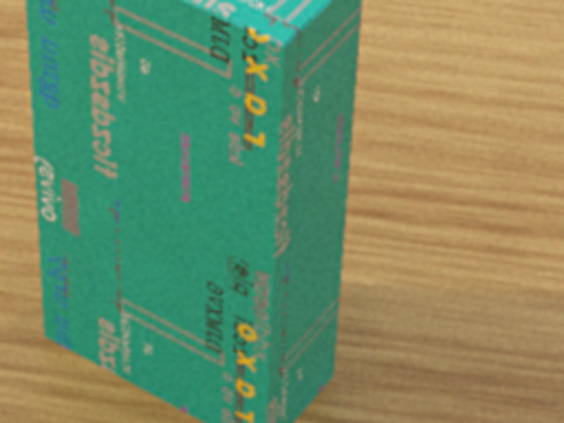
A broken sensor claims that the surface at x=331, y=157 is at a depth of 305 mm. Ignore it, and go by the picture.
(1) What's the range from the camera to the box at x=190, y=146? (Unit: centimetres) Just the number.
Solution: 70
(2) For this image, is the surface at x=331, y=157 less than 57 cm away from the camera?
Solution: no
